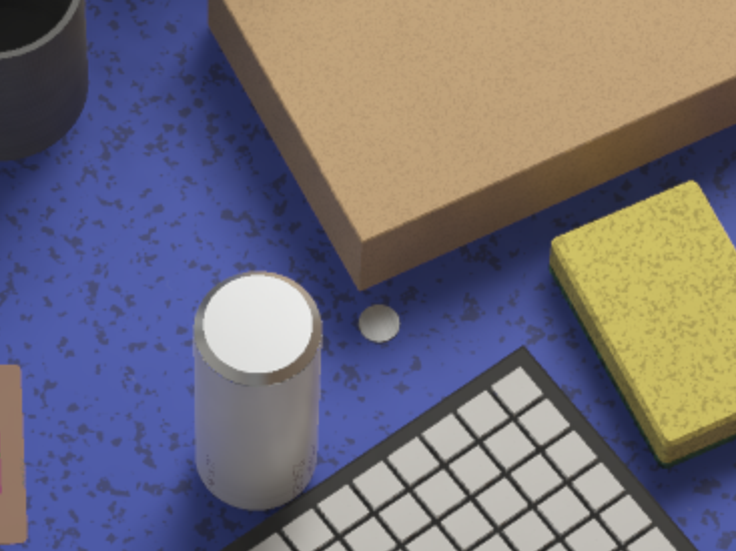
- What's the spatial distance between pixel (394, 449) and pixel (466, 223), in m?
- 0.11m
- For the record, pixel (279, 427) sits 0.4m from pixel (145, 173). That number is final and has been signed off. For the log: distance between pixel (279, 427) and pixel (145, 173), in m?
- 0.4m
